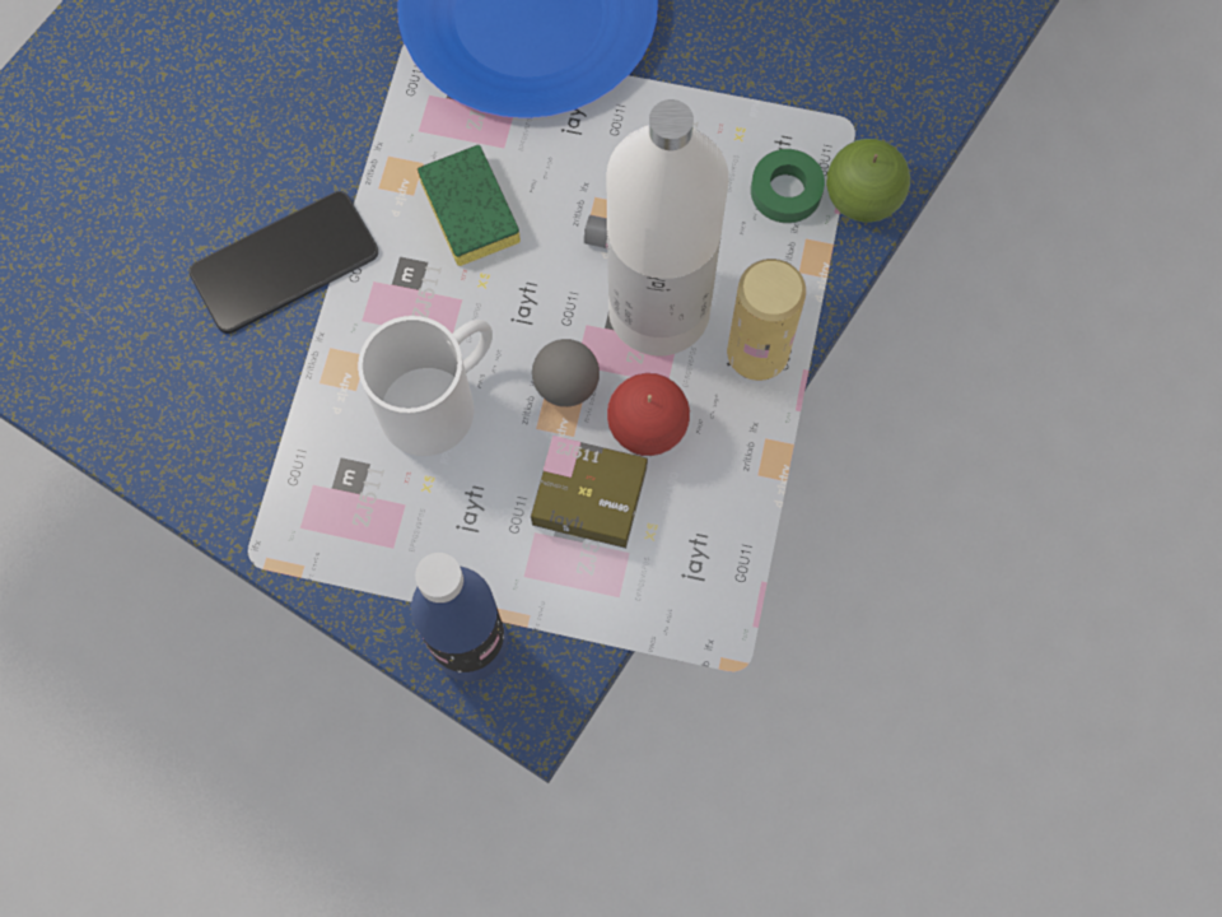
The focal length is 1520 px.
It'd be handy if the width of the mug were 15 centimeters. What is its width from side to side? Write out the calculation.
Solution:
Depth ≈ 121.1 cm
Edge pixels: (362, 382), (469, 388)
Size in the image = sqrt((469 - 362)^2 + (388 - 382)^2) = 107 px
Physical size = depth * size in the image / focal length = 121.1 * 107 / 1520 = 8.5 cm
